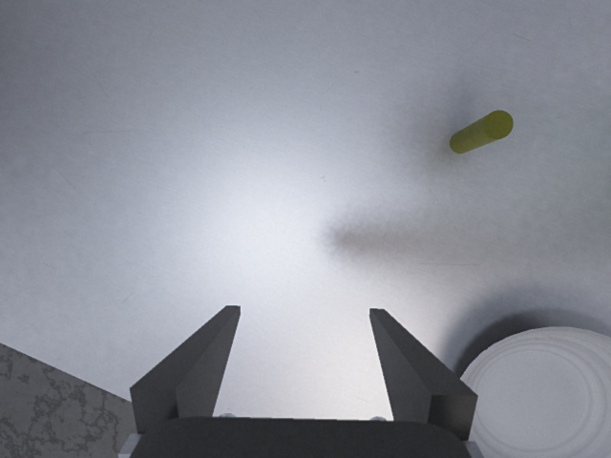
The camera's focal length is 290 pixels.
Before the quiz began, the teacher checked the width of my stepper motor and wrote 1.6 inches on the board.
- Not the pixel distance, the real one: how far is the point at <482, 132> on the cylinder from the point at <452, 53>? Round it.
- ~4 inches.
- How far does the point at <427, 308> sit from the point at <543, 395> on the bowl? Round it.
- ~5 inches.
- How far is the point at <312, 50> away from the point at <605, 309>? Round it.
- ~14 inches.
